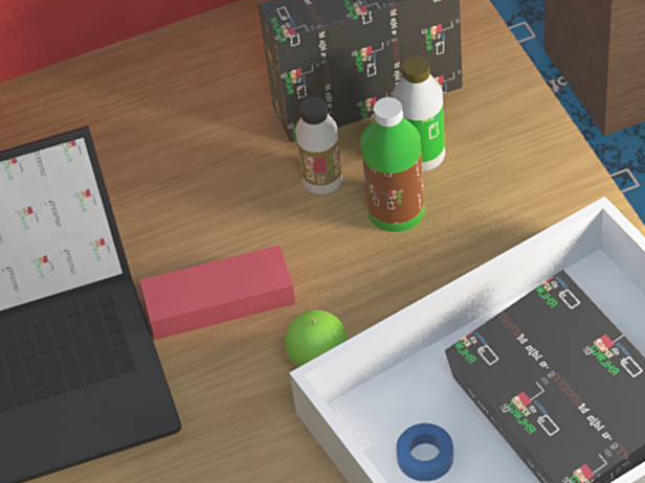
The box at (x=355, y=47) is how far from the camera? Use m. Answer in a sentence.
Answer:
I'd estimate 2.13m.
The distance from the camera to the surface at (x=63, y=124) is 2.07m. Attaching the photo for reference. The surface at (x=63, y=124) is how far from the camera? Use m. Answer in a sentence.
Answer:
It's 2.07m away.
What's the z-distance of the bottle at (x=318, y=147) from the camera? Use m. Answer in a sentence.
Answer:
The depth is 1.92m.
